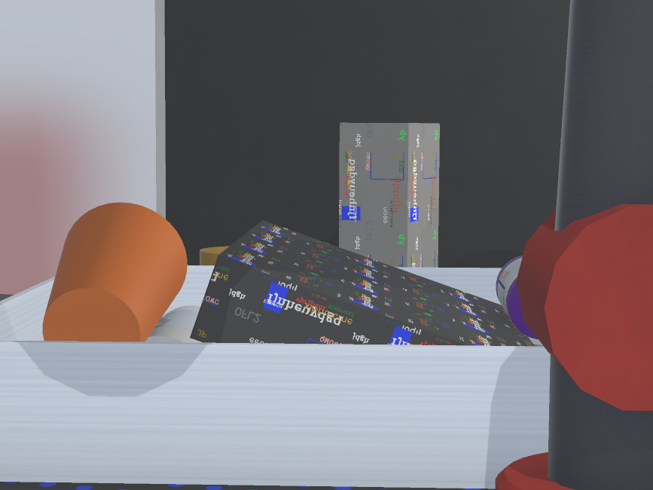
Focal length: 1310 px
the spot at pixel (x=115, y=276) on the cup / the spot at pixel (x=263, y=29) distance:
74.8 centimeters
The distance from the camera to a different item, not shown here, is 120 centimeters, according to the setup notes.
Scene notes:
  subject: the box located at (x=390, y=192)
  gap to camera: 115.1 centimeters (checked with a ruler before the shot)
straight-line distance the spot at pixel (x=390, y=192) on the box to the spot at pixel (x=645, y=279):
65 centimeters
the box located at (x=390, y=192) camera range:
115.1 centimeters
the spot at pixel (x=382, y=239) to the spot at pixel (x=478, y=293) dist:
14.6 centimeters
